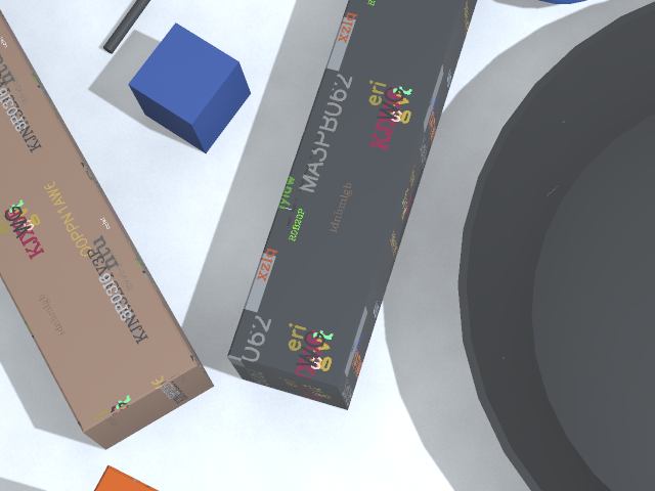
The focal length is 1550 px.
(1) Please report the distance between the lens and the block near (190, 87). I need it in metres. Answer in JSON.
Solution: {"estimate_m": 0.6}
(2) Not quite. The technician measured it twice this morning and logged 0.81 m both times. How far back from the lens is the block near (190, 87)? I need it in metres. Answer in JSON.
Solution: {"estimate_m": 0.81}
